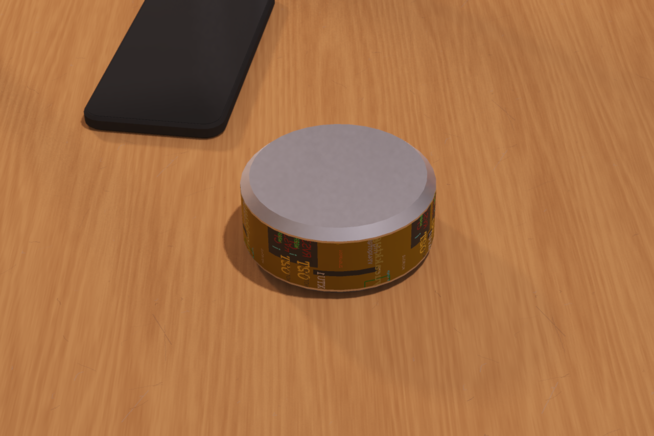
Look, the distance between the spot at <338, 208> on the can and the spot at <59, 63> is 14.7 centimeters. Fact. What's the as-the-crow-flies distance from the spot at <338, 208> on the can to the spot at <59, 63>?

14.7 centimeters

